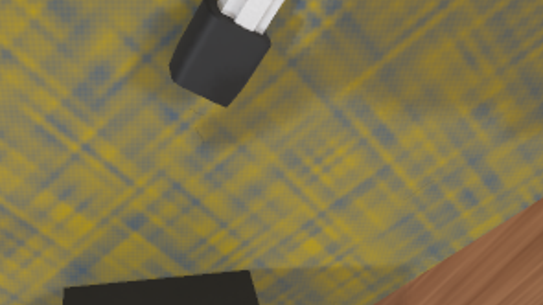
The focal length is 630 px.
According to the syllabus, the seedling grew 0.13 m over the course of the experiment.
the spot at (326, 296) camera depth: 0.223 m.
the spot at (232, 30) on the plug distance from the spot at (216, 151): 0.043 m.
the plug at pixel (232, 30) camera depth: 0.149 m.
